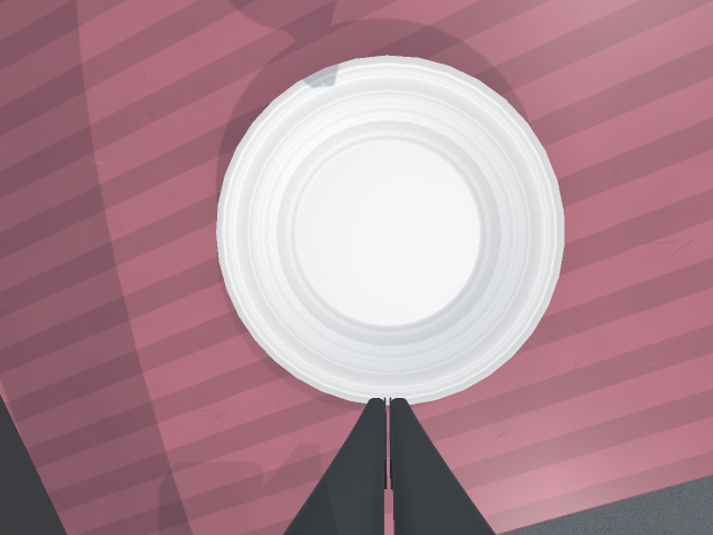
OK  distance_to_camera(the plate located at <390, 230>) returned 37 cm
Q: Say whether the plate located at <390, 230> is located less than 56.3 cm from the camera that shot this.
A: yes
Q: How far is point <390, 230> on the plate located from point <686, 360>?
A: approx. 23.1 cm
